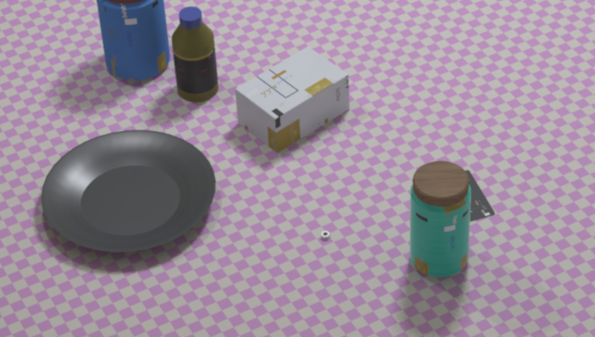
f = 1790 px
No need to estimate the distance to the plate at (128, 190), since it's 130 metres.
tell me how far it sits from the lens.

130 metres can't be right. It looks like about 2.27 metres.

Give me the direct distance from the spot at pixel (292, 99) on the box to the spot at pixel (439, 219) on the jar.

Around 0.32 metres.

